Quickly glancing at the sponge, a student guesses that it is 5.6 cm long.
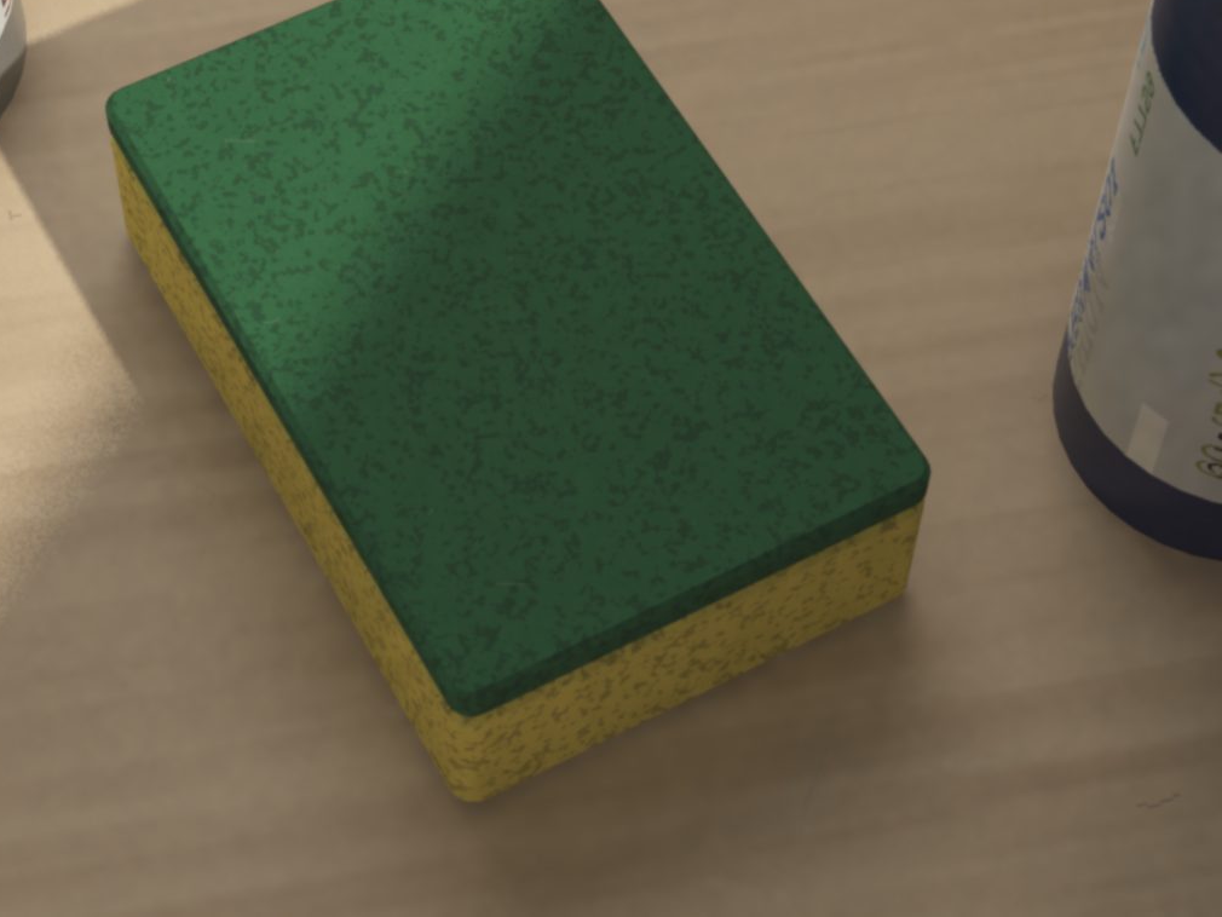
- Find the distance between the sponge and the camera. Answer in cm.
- 42.6 cm
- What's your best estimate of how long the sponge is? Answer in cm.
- 11.2 cm
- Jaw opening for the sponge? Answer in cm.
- 7.5 cm
